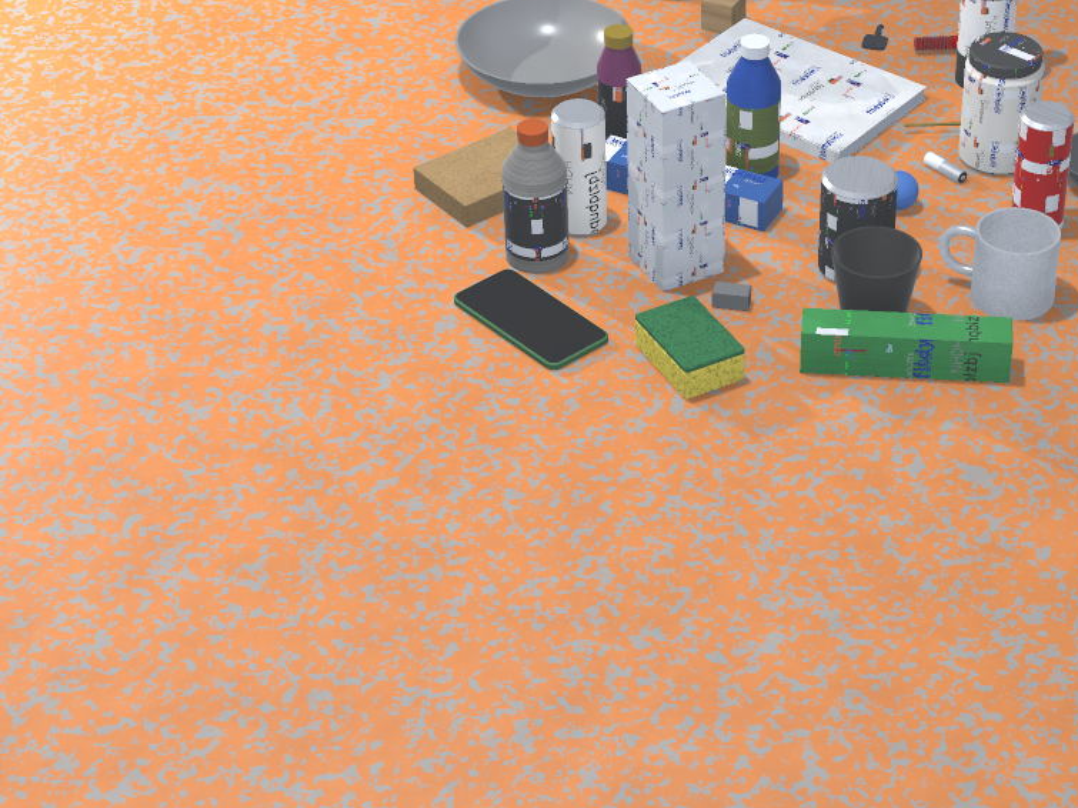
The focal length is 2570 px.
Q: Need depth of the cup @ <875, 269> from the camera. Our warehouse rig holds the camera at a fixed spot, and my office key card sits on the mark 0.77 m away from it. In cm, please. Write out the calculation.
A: Actual size ≈ 7.7 cm
Opposite edges: (835, 266), (917, 270)
Apparent size = √((917 - 835)² + (270 - 266)²) = 82 px
Depth = focal length · actual size / apparent size = 2570 · 7.7 / 82 = 241.3 cm
